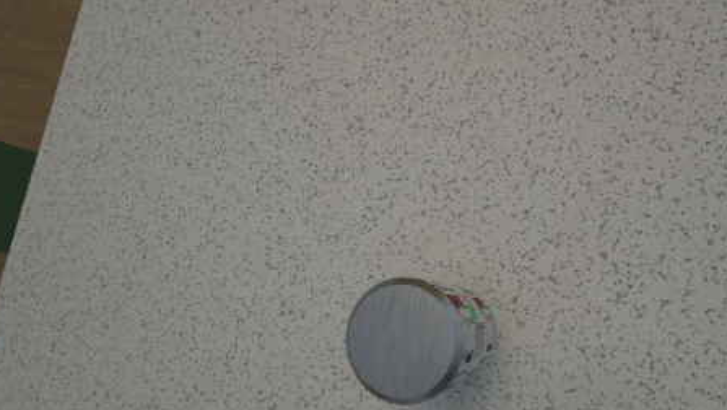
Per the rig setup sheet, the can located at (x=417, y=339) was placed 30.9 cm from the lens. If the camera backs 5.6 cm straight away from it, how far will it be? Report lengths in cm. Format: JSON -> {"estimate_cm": 36.5}
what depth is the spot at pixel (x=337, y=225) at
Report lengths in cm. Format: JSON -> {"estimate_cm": 53.1}
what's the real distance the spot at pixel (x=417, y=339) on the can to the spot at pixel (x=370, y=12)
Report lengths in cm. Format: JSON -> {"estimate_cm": 40.7}
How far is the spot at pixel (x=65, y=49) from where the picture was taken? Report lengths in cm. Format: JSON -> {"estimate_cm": 245}
